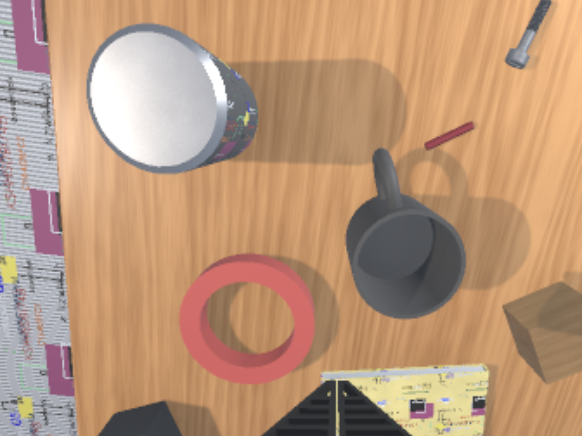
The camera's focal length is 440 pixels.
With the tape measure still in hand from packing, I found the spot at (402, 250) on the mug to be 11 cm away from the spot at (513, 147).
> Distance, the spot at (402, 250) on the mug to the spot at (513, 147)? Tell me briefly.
It comes to 11 cm.
